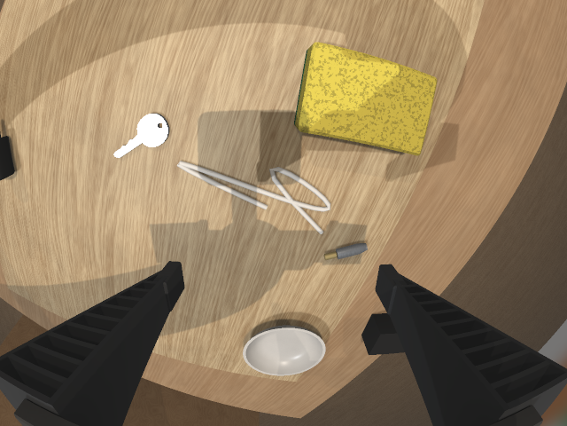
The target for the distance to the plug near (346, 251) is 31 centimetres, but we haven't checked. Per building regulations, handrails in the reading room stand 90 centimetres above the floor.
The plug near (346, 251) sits 22 centimetres from the camera.
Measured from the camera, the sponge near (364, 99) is 15 centimetres away.
